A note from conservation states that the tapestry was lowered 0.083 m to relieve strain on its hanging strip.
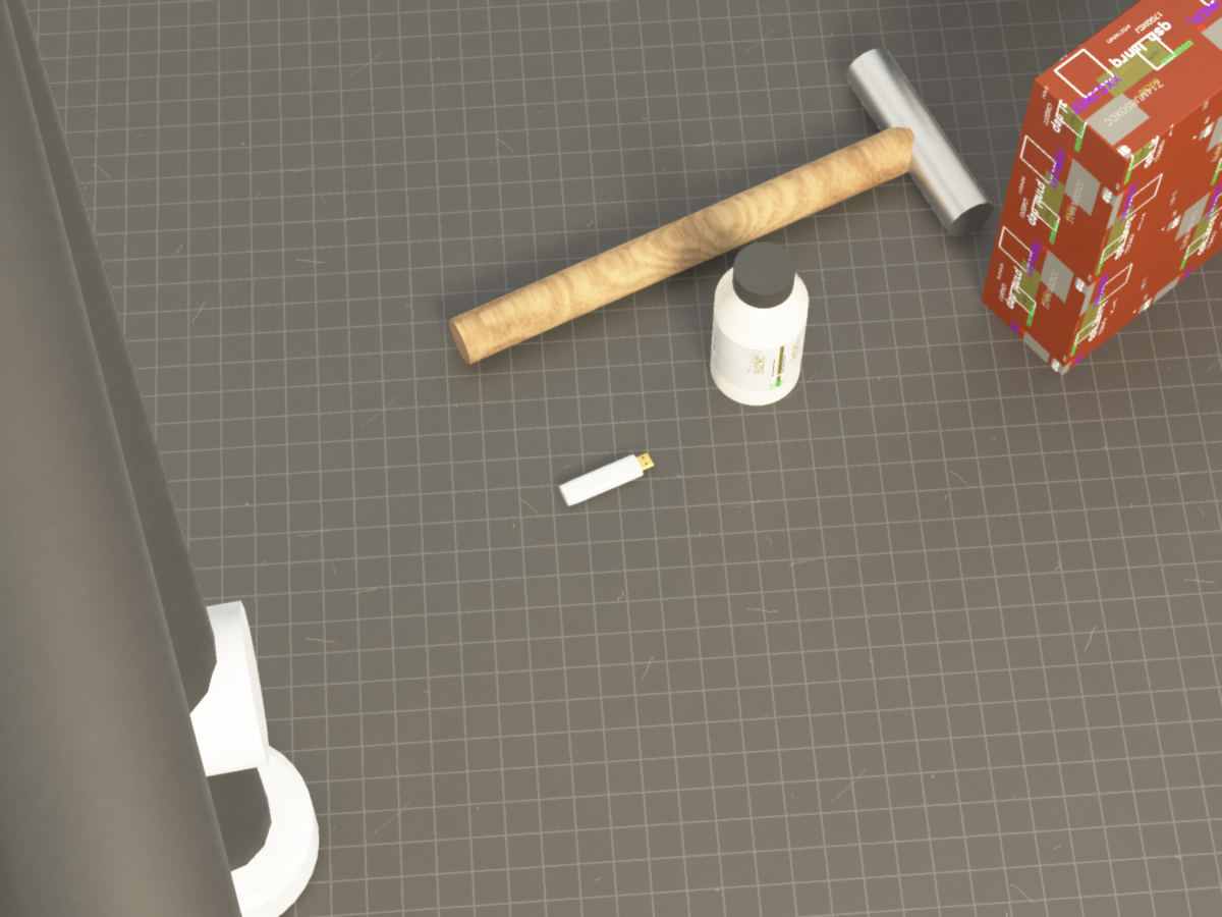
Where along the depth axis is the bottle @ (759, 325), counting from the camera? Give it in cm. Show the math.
True size ~ 4.5 cm
Edge pixels: (712, 319), (805, 327)
Size in the image = sqrt((805 - 712)**2 + (327 - 319)**2) = 93 px
Focal length ~ 2640 px
Distance from the camera = focal length * true size / size in the image = 2640 * 4.5 / 93 = 127.7 cm
